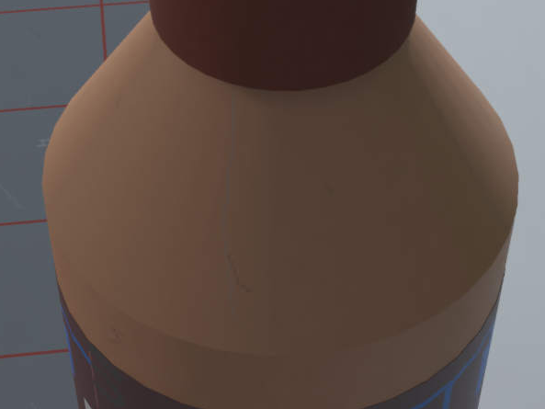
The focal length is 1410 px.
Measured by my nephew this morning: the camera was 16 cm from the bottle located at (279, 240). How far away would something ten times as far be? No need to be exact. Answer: 160 cm
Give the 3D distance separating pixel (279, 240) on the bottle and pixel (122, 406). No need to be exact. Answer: About 4 cm
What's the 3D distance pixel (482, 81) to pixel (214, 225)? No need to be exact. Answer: About 18 cm
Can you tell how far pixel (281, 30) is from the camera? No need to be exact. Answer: About 15 cm
